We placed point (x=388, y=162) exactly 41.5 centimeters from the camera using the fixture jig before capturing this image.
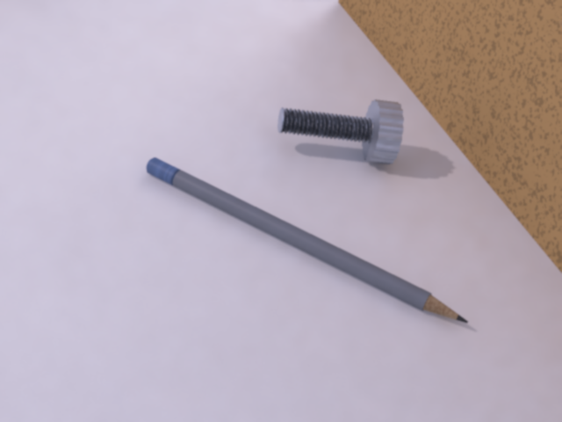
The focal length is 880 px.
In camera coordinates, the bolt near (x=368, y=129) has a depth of 41.3 centimeters.
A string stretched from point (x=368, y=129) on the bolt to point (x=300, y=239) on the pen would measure 8.7 centimeters.
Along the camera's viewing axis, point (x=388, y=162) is 41.5 centimeters out.
